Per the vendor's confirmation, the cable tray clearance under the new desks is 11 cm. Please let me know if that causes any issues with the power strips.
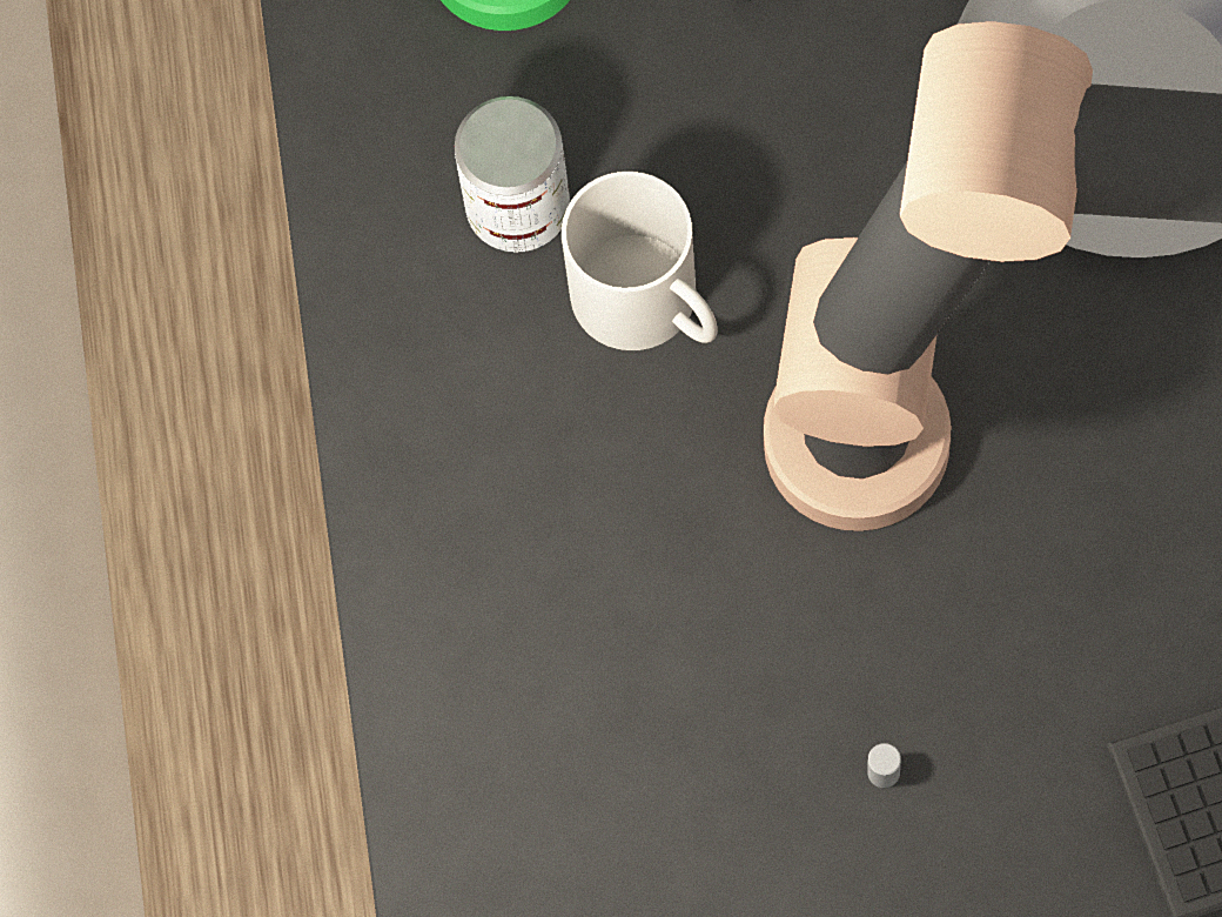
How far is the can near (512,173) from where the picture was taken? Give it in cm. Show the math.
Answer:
Real size ≈ 7.2 cm
Edges: (461, 183), (564, 165)
Size in the image = √((564 - 461)² + (183 - 165)²) = 105 px
Focal length ≈ 4370 px
Depth = focal length × real size / size in the image = 4370 × 7.2 / 105 = 299.7 cm
